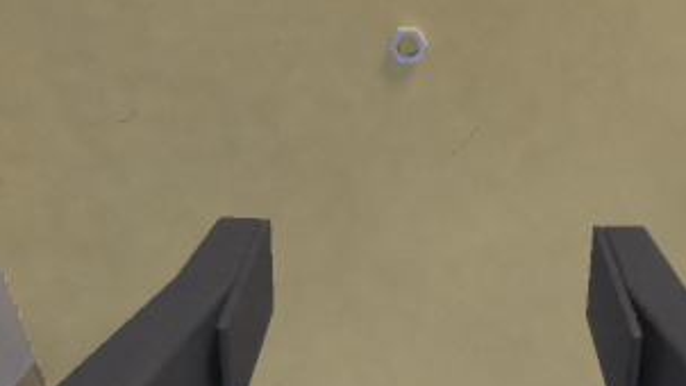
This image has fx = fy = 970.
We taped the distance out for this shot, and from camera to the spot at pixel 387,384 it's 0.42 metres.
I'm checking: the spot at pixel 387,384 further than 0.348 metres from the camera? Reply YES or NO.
YES
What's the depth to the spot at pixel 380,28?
0.365 metres
